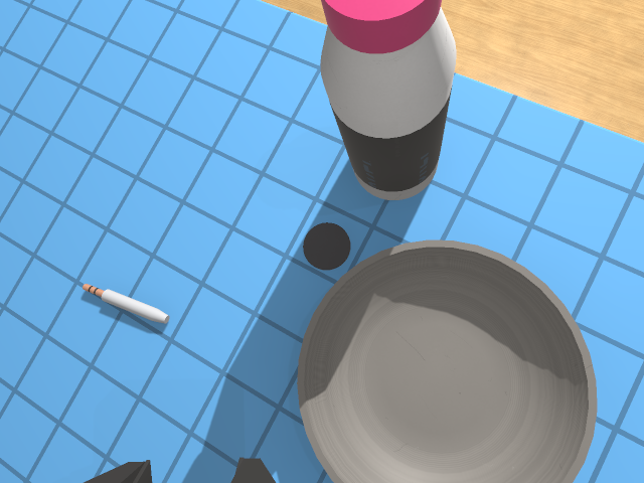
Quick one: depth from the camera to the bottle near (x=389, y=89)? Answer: 12.9 centimeters
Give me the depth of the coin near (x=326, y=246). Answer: 22.6 centimeters
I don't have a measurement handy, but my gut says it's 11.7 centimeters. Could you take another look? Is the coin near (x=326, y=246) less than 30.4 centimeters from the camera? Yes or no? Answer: yes
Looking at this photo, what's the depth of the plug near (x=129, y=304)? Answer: 23.5 centimeters
